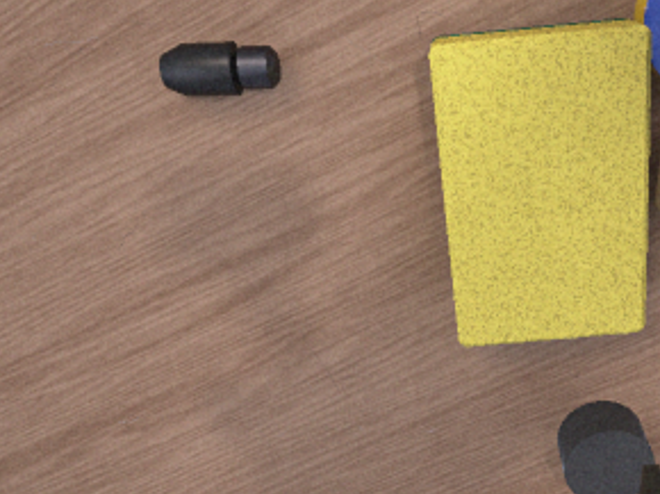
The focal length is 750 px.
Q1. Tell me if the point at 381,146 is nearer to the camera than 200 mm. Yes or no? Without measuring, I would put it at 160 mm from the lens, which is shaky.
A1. No

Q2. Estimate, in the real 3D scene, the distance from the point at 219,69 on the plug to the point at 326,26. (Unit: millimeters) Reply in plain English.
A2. Somewhere around 40 mm.

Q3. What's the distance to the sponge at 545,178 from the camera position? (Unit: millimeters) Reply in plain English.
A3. Around 252 mm.

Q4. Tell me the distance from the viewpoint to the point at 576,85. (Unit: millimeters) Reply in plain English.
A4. 240 mm, roughly.

